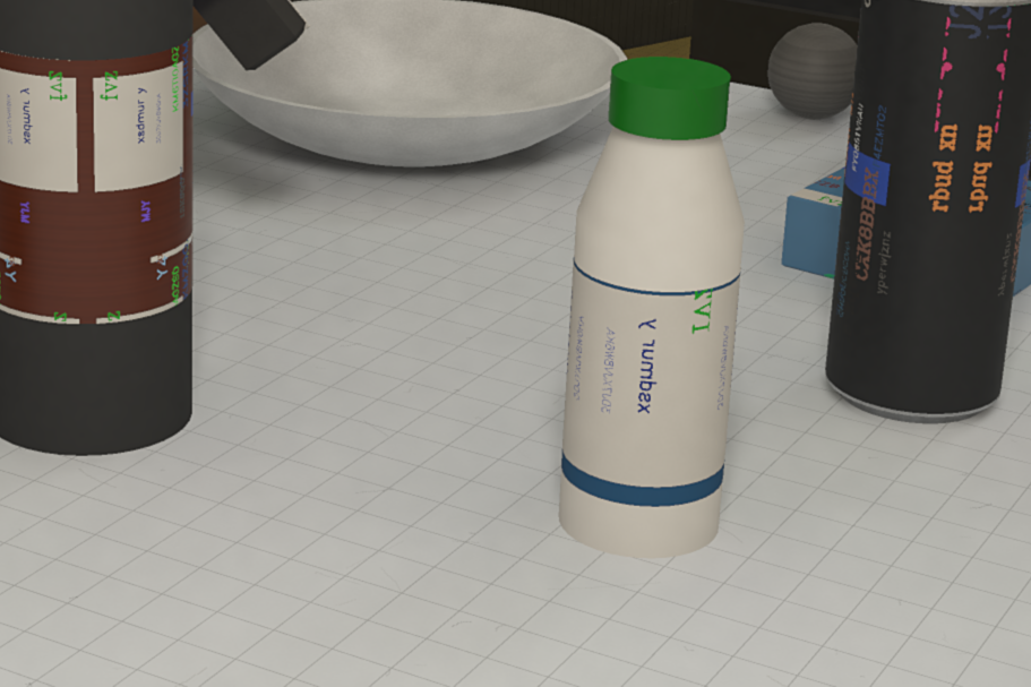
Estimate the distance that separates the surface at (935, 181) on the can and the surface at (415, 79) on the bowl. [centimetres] About 36.4 centimeters.
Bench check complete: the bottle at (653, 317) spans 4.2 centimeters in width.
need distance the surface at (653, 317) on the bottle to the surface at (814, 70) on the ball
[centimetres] About 39.5 centimeters.
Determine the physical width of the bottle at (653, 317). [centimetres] 4.2 centimeters.
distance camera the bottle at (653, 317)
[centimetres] About 59.9 centimeters.
